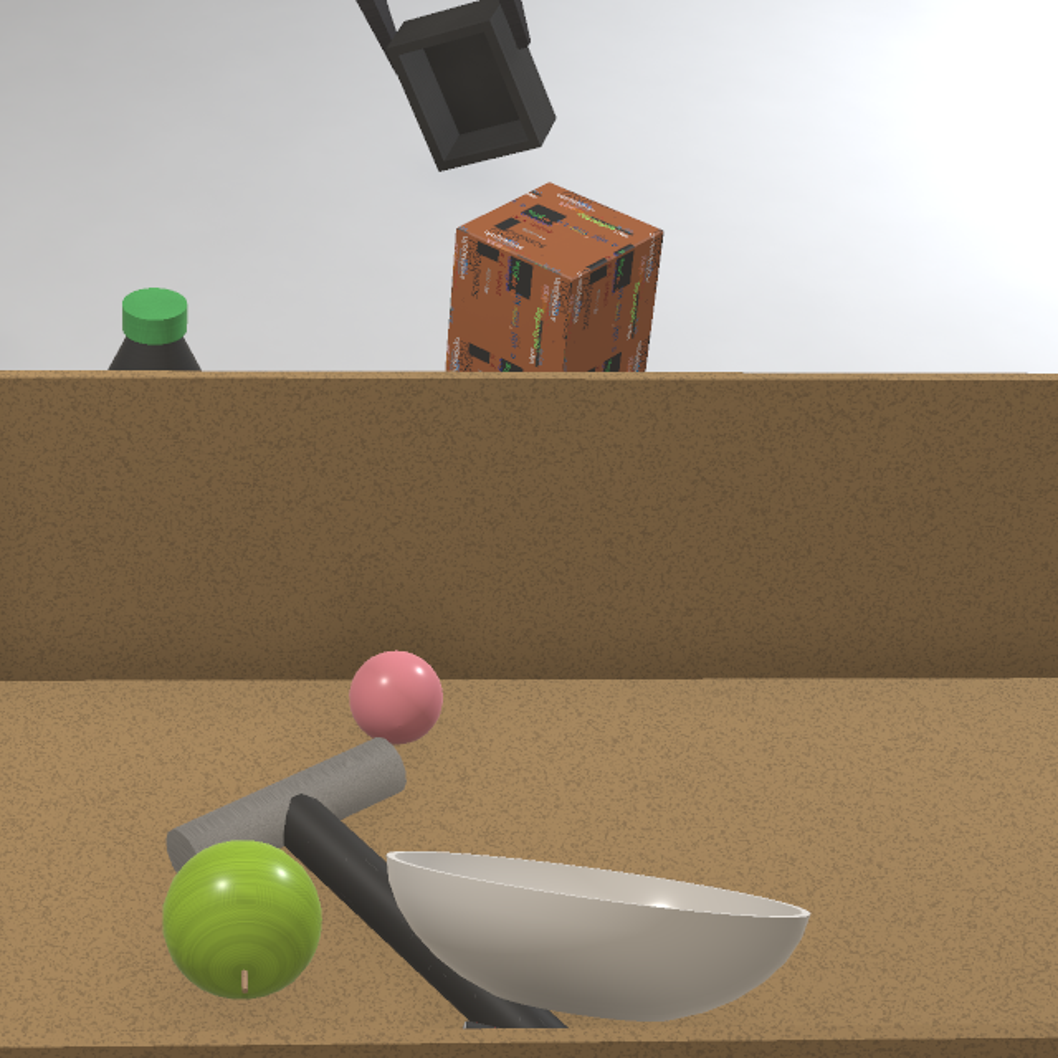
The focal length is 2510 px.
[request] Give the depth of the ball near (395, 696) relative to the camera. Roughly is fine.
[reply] 112 centimetres
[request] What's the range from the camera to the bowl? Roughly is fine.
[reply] 89 centimetres
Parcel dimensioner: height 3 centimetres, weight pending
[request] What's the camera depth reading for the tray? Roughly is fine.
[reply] 162 centimetres
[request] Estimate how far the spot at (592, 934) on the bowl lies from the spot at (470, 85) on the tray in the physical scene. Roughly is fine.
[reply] 85 centimetres
